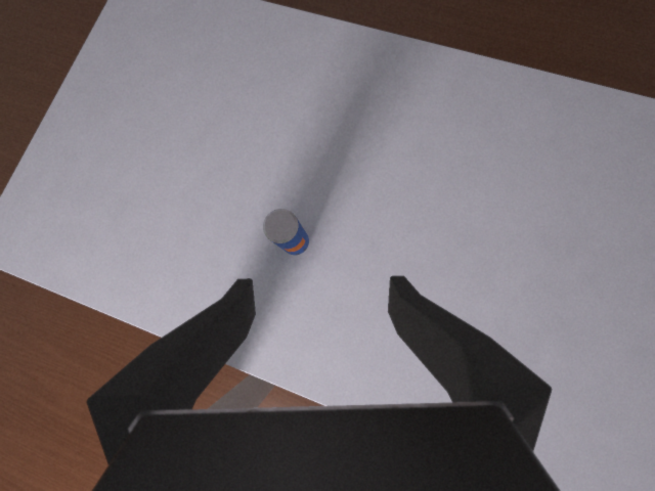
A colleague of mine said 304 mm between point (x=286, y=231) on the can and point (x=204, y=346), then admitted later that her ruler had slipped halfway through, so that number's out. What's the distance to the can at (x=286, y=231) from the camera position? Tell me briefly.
426 mm.

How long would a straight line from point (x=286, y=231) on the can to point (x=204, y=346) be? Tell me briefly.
About 326 mm apart.

